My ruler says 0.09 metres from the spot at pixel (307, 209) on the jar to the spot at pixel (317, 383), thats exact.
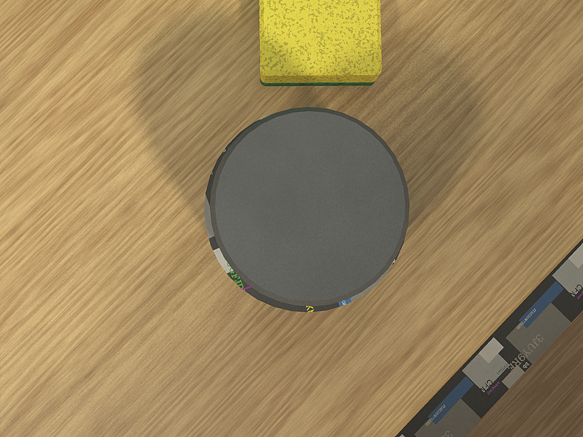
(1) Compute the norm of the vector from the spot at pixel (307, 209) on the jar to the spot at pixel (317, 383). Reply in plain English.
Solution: Straight line: 0.09 metres.
